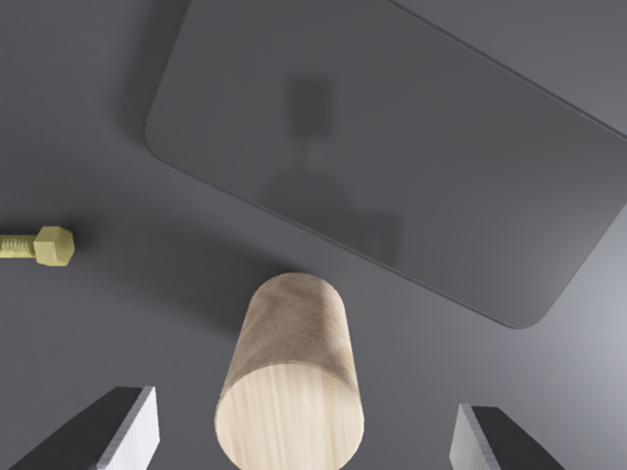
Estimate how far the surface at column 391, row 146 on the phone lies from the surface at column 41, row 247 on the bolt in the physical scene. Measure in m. around 0.12 meters
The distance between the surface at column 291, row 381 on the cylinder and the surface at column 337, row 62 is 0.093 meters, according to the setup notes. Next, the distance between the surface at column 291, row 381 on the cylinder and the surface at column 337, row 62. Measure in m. 0.093 meters
